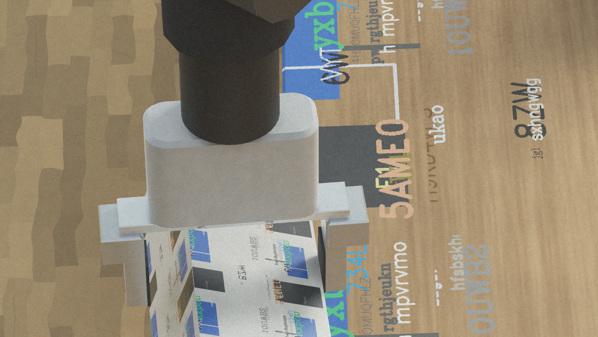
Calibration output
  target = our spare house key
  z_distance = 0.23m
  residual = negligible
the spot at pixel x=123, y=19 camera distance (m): 2.7
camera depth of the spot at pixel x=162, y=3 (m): 1.28
